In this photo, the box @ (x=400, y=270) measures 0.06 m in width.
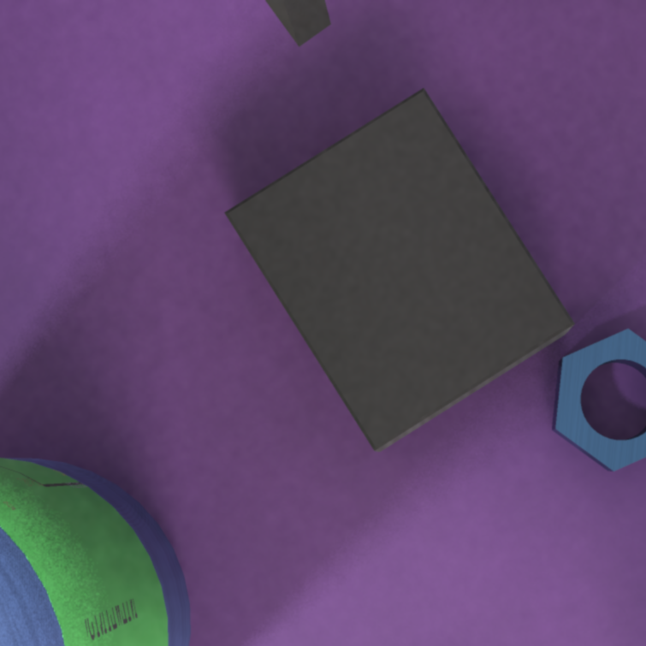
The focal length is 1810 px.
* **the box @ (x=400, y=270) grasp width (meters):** 0.06
